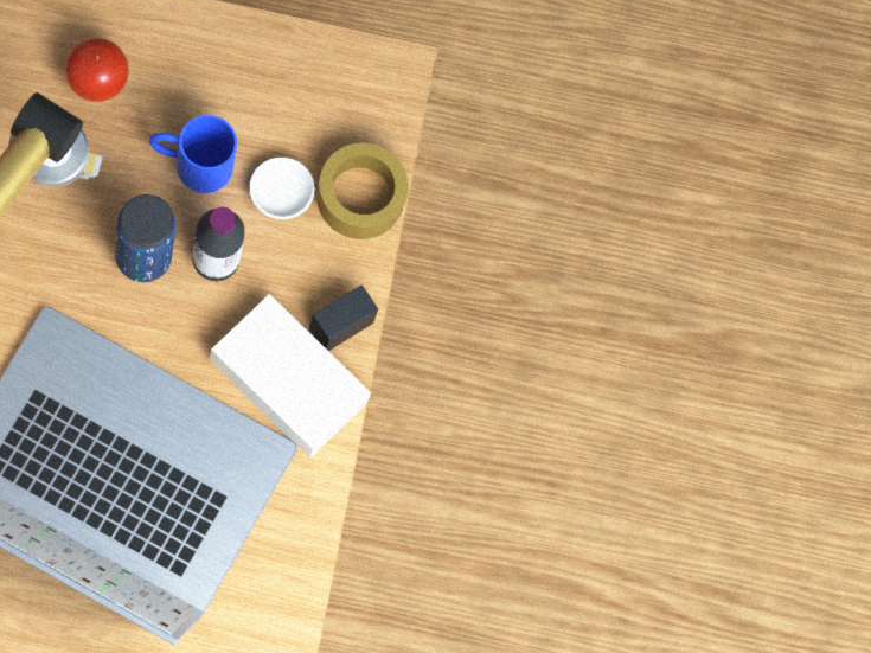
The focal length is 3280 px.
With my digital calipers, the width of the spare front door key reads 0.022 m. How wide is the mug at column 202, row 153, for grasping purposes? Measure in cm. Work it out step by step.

Distance ~ 397.0 cm
Endpoints: (176, 170), (229, 124)
Size in the image = sqrt((229 - 176)**2 + (170 - 124)**2) = 70 px
Actual size = distance * size in the image / focal length = 397.0 * 70 / 3280 = 8.5 cm
